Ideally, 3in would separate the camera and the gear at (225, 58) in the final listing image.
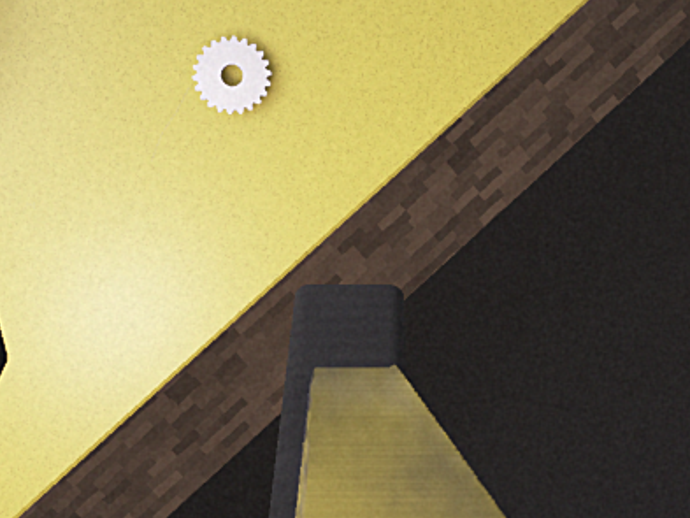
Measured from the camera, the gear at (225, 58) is 17in away.
